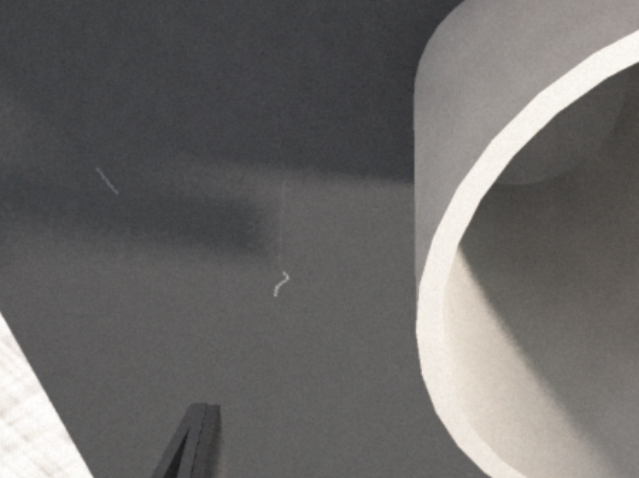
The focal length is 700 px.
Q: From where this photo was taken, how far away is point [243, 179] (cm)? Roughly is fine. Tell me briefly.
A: Its depth is about 18 cm.
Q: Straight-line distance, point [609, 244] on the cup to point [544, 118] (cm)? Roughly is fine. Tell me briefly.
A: I get 9 cm.
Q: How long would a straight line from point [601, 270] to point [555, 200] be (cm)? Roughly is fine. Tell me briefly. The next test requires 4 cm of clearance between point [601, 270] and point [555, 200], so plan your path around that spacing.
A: Just about 3 cm.
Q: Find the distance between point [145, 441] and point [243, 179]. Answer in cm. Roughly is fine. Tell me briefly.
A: They're about 9 cm apart.
